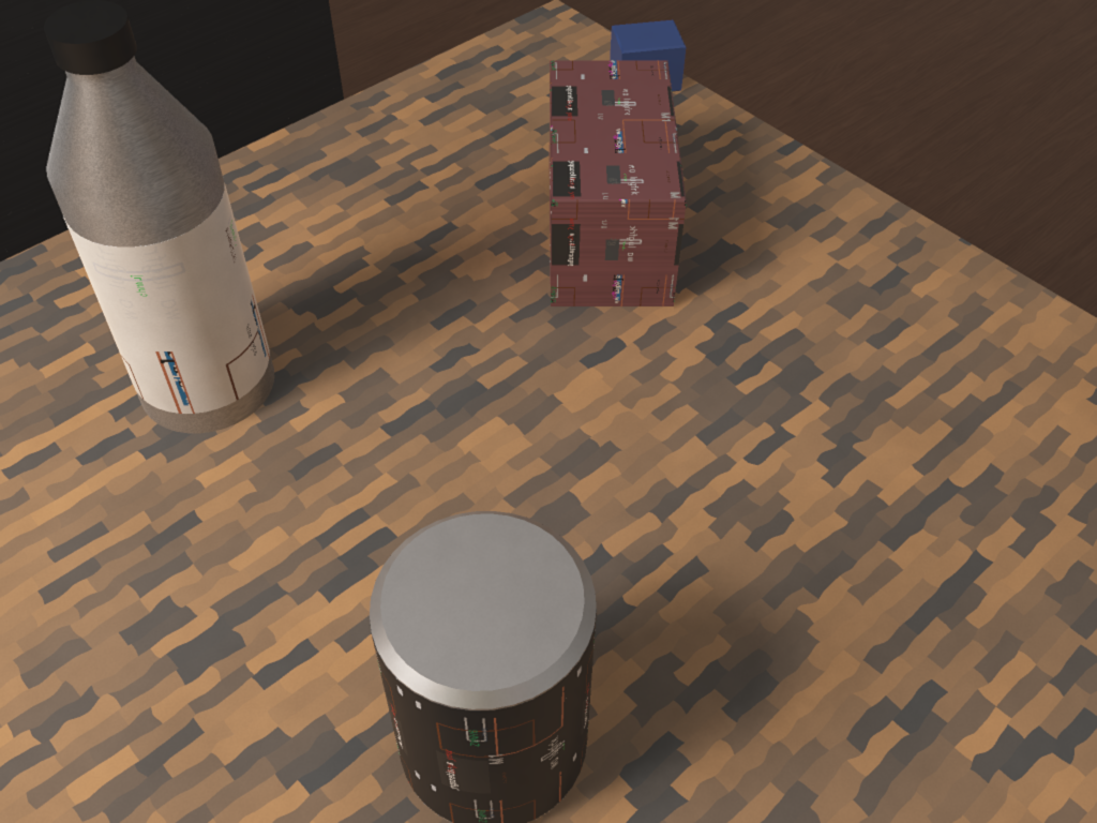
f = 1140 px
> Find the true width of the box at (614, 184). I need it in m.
0.066m.
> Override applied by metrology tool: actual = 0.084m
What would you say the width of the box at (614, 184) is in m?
0.084m.
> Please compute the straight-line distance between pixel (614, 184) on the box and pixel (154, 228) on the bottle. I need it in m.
0.282m.
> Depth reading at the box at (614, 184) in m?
0.717m.
